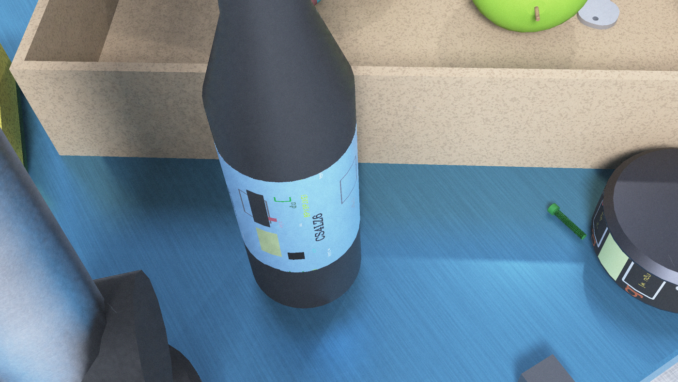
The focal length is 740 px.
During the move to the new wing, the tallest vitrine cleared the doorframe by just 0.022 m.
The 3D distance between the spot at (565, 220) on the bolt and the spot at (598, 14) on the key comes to 0.166 m.
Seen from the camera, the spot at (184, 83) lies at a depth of 0.39 m.
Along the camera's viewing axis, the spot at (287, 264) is 0.348 m out.
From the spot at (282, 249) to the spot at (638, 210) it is 0.18 m.
